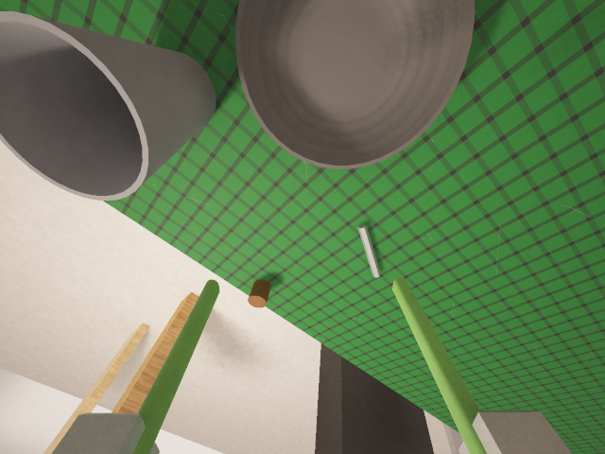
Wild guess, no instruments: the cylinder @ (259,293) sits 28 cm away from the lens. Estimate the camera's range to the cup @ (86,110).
16.1 cm
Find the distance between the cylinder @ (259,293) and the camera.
30.8 cm
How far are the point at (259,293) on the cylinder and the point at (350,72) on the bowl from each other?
24.8 cm
